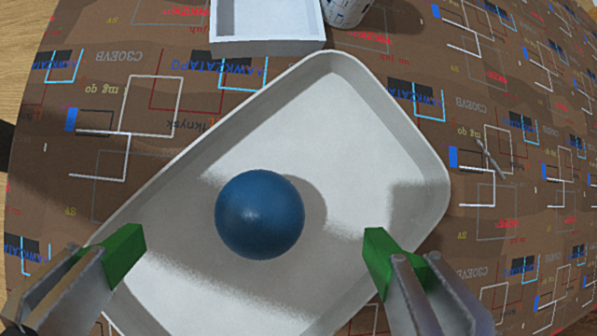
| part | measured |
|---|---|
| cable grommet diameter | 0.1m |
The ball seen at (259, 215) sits 0.18m from the camera.
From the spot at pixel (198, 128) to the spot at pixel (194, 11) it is 0.13m.
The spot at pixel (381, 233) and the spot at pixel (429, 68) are 0.26m apart.
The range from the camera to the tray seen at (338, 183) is 0.26m.
